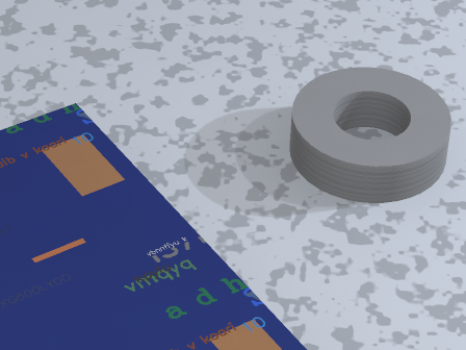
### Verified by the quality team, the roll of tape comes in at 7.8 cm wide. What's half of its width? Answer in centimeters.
3.9 cm

